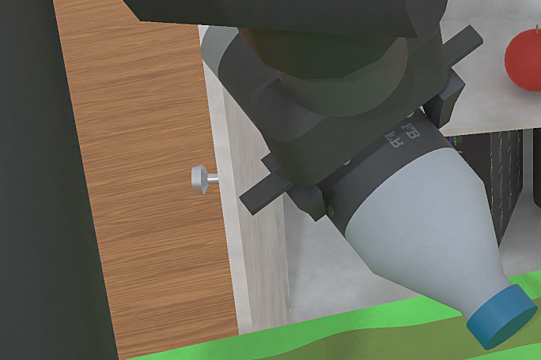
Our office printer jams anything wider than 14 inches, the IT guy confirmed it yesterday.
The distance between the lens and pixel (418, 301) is 30.1 inches.
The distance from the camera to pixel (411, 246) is 25.2 inches.
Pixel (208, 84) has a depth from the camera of 49.9 inches.
